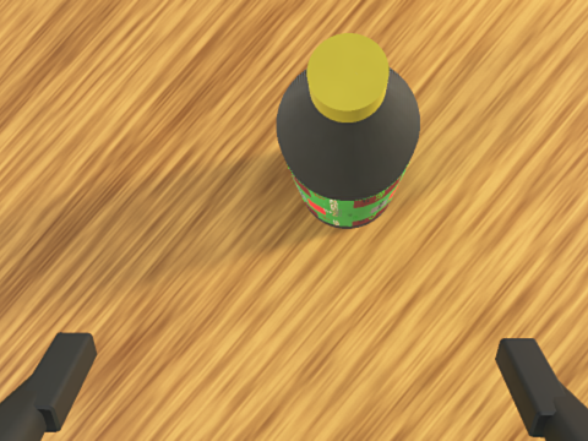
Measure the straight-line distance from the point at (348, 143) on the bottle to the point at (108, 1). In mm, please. About 300 mm.
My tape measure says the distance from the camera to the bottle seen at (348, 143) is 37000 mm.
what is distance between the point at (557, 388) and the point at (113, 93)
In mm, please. About 380 mm.
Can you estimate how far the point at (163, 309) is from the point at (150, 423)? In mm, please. About 79 mm.
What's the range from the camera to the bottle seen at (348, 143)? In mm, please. About 212 mm, going by the photo. Is 37000 mm a typo?
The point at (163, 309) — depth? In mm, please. About 371 mm.
